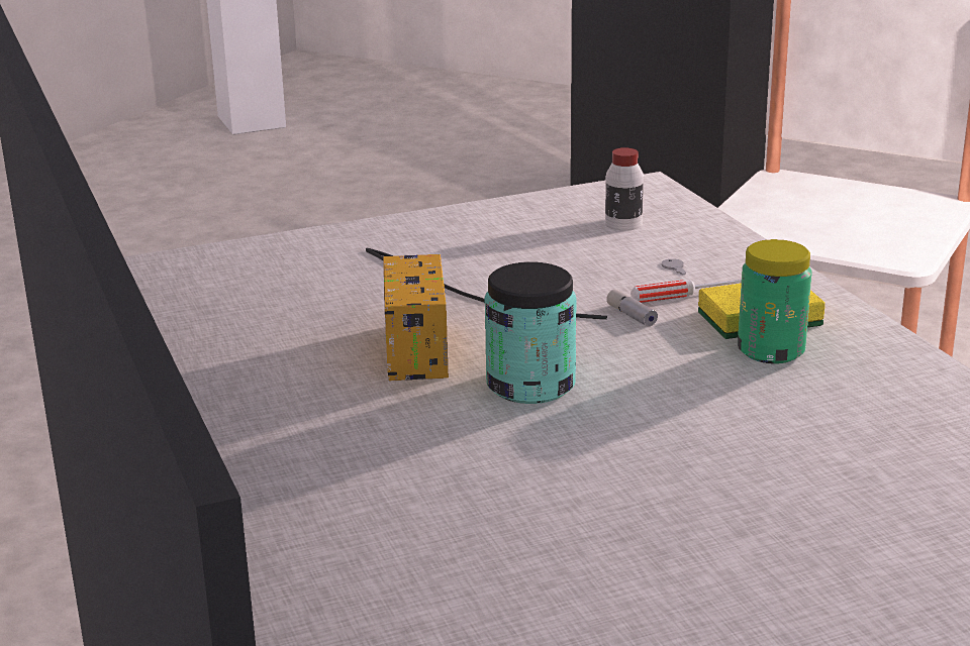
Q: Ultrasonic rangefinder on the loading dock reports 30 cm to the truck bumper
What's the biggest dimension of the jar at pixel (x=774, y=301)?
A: 12 cm
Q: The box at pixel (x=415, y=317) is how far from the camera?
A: 140 cm
